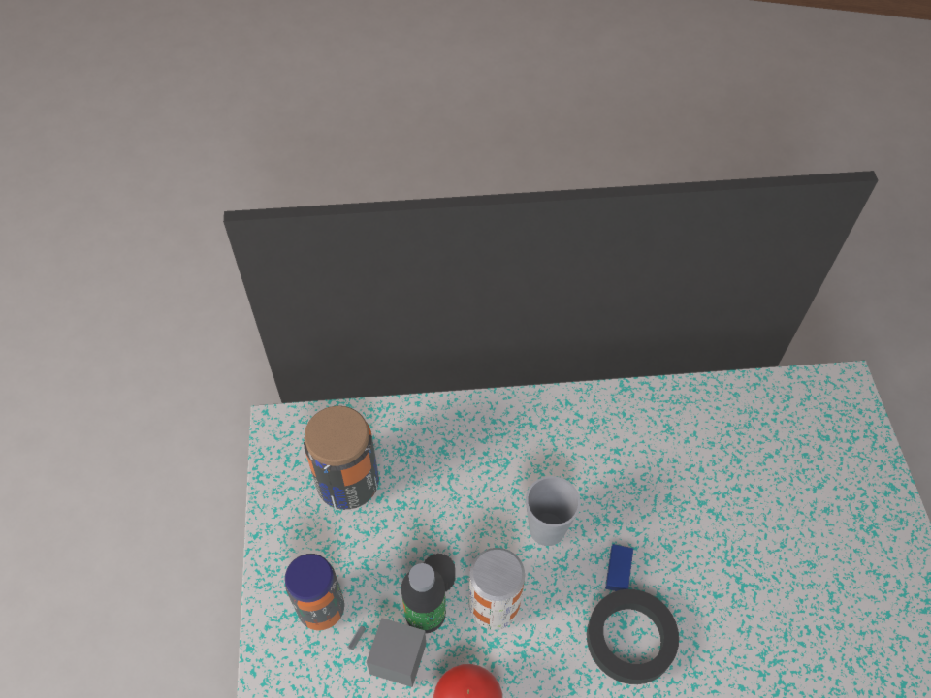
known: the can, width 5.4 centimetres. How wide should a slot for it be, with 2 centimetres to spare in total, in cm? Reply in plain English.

It works out to 7.4 centimetres.

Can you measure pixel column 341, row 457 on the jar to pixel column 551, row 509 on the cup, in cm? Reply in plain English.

It comes to 26.5 centimetres.

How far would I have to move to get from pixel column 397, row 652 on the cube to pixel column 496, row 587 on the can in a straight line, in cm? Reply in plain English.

Straight line: 12.8 centimetres.

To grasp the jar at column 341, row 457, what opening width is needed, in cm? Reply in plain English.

7.3 centimetres

